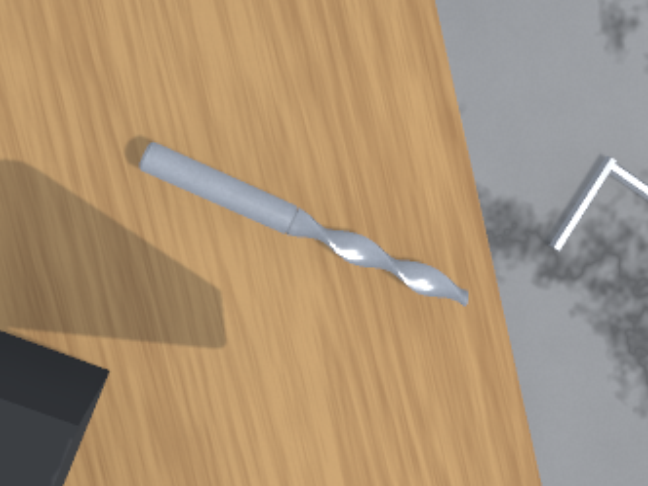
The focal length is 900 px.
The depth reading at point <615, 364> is 20.9 centimetres.
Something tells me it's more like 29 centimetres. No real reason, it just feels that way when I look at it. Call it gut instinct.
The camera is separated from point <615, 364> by 20.9 centimetres.
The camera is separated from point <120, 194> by 19.4 centimetres.
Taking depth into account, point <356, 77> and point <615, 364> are 9 centimetres apart.
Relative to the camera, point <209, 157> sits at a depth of 19.5 centimetres.
